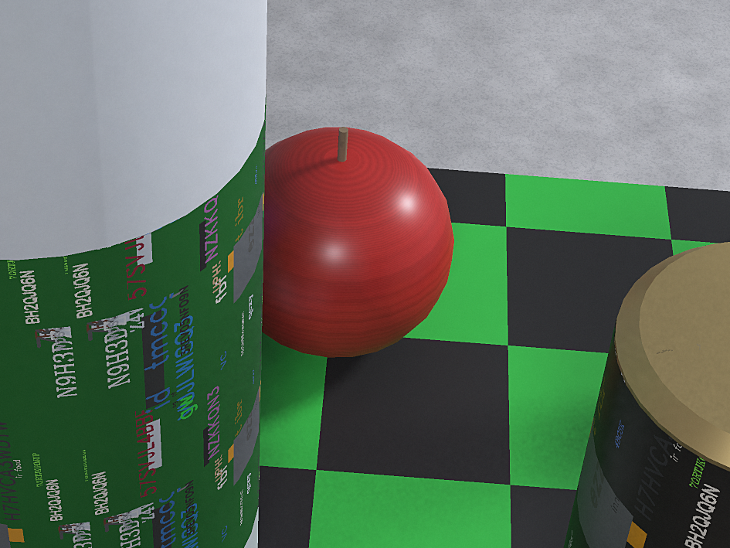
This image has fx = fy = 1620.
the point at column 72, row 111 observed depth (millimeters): 253
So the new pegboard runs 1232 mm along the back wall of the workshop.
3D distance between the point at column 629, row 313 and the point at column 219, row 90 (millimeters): 98
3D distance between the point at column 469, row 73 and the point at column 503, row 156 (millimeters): 145
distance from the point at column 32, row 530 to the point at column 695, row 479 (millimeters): 130
